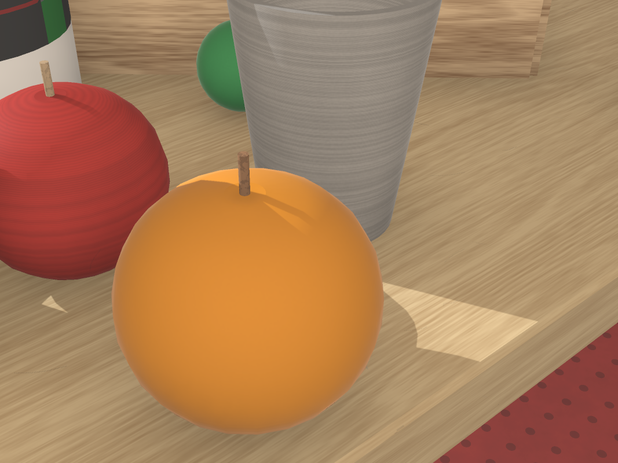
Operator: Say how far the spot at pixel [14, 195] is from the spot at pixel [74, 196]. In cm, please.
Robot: 1.6 cm
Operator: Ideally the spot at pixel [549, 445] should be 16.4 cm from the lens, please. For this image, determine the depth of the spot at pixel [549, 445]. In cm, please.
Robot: About 134.8 cm from the camera.
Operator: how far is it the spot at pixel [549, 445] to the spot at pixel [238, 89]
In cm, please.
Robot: About 119.3 cm.
